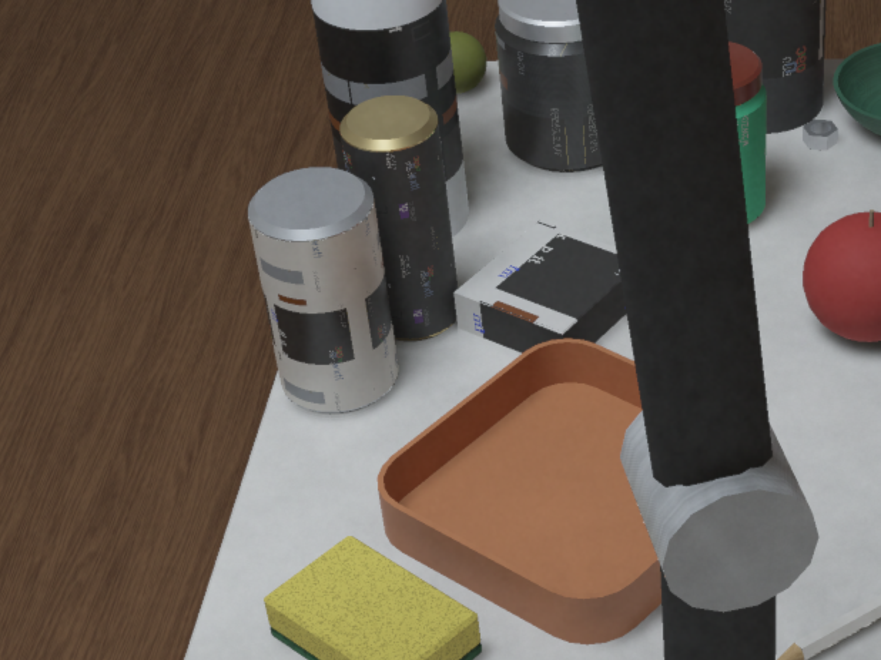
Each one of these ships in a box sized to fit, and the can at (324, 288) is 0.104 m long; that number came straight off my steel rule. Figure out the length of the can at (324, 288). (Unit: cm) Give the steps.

Actual span = 10.4 cm (your figure)
Answer: 10.4 cm
